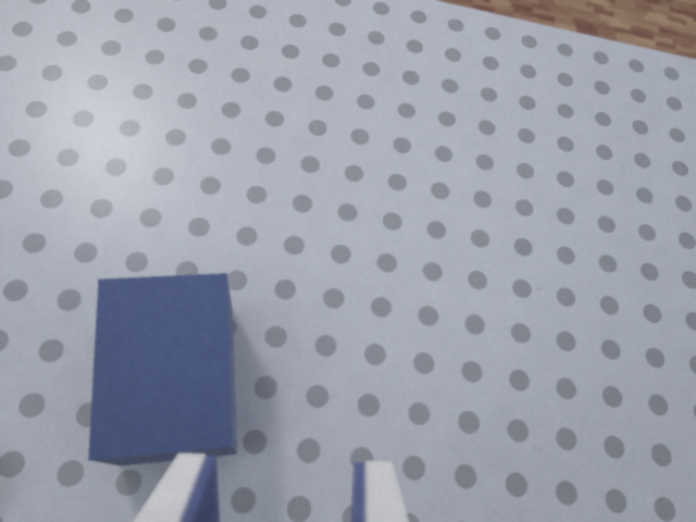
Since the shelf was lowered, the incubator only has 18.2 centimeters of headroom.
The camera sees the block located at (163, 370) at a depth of 14.4 centimeters.
